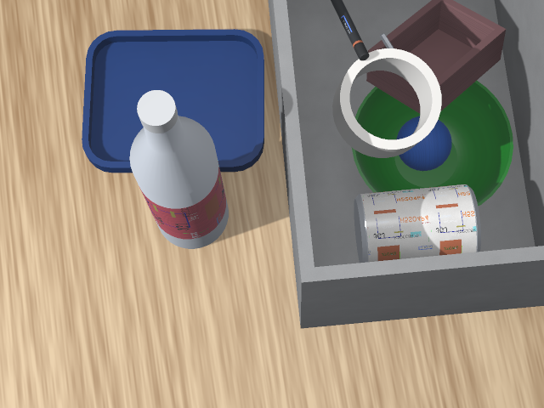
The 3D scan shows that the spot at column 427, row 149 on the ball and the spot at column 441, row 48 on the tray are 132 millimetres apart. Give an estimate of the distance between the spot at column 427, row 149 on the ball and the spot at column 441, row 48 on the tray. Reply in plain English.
It's 132 millimetres.
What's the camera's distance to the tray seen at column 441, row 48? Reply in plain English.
That's 1283 millimetres.
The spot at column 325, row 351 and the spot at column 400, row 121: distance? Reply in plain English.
It comes to 297 millimetres.
